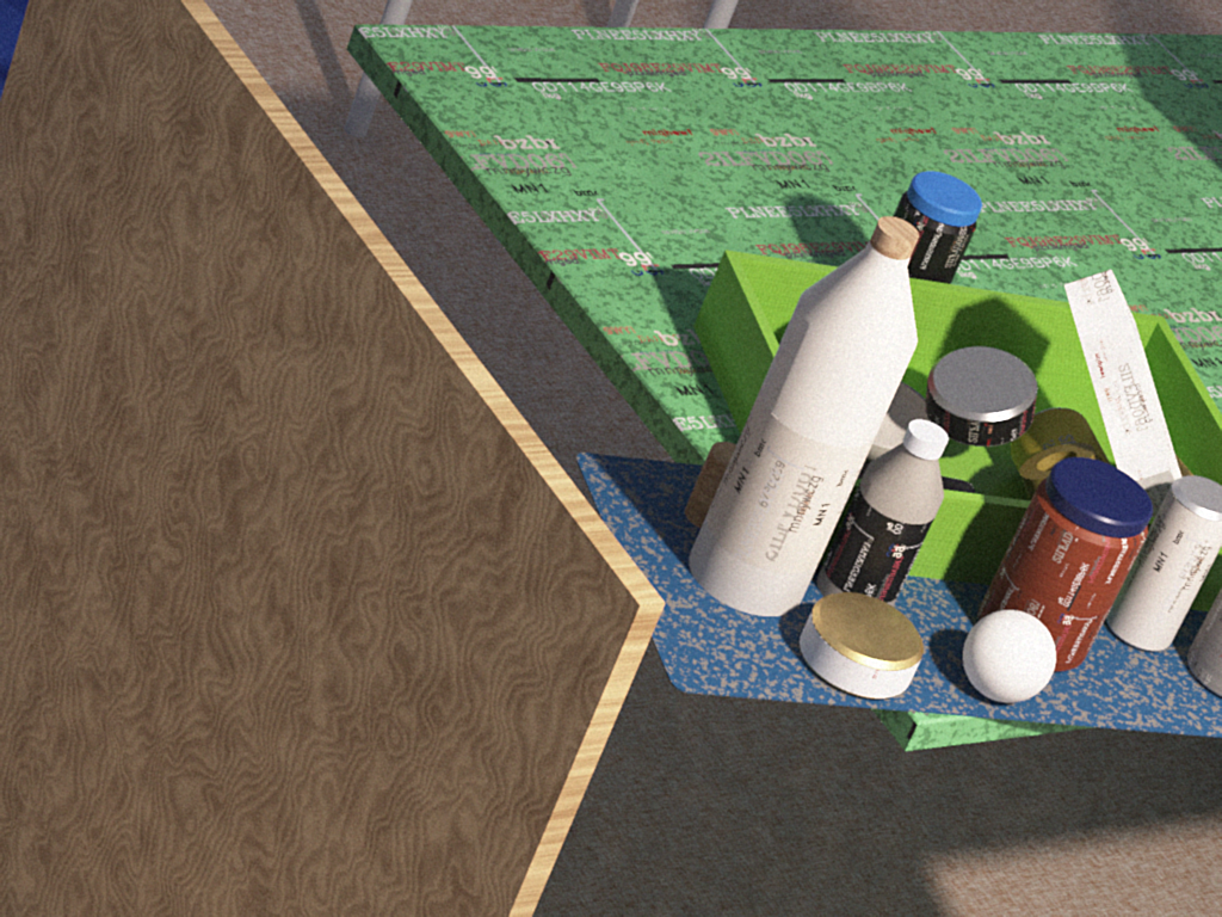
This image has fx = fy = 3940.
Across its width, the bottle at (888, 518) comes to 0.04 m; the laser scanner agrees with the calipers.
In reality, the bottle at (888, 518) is 0.04 m wide.
